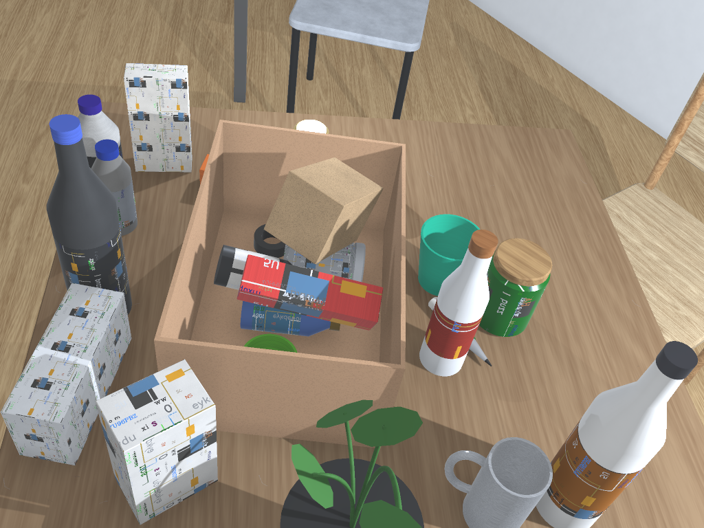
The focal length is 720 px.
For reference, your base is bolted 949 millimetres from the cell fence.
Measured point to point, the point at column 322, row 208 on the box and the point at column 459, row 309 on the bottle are 203 millimetres apart.
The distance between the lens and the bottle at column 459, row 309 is 855 millimetres.
